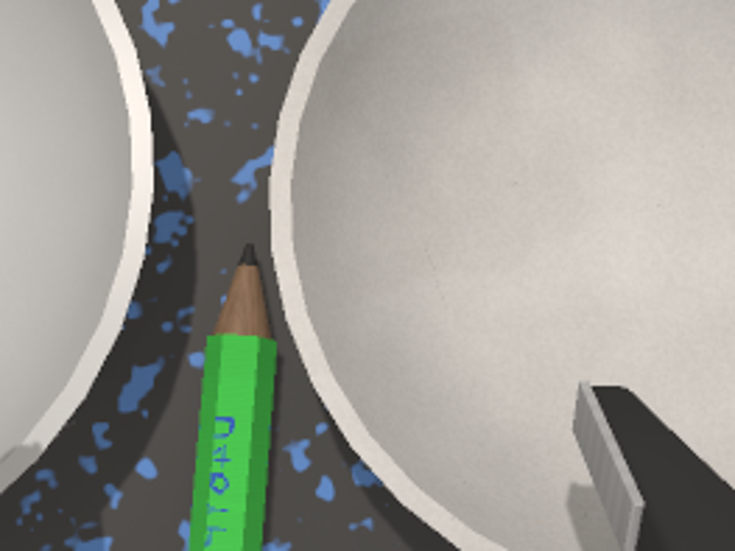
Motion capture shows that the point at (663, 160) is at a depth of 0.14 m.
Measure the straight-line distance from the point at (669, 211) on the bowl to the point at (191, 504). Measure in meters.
0.069
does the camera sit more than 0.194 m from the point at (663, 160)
no
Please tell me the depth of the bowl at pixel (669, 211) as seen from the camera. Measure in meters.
0.139
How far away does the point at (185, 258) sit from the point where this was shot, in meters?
0.136
